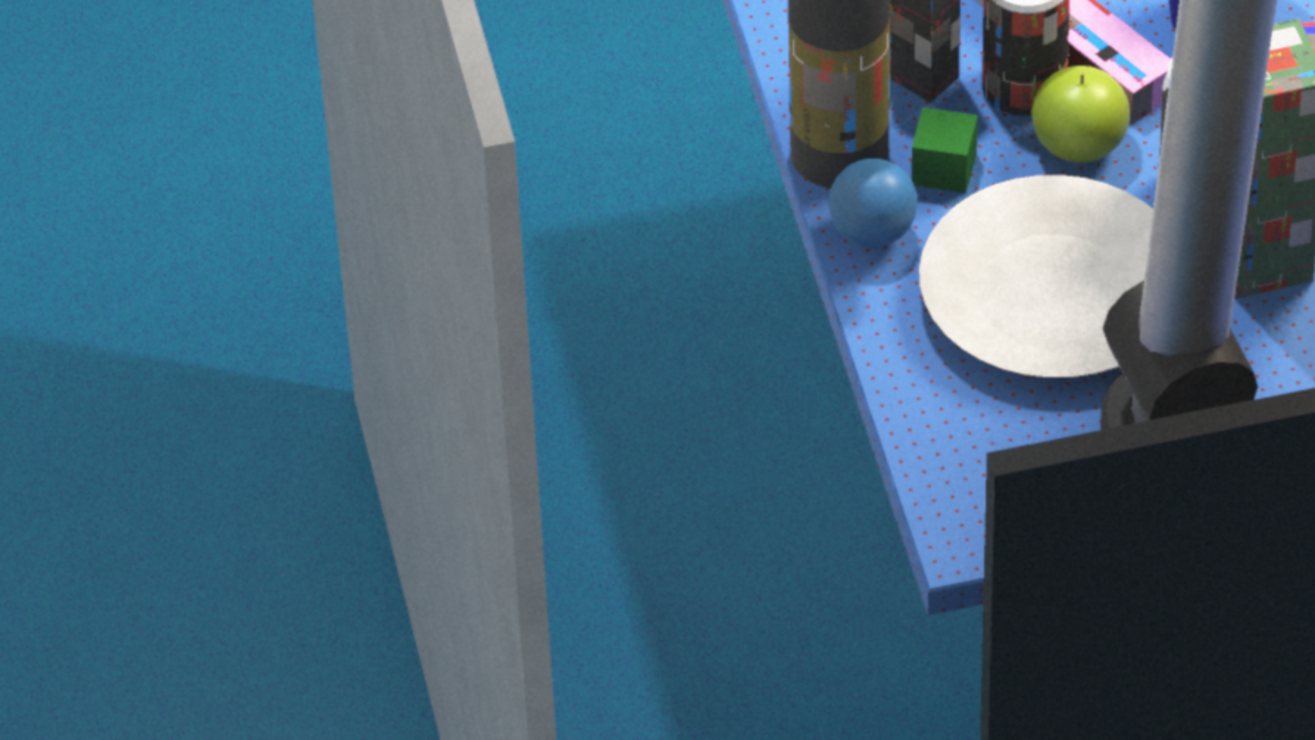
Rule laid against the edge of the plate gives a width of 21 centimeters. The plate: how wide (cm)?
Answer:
21
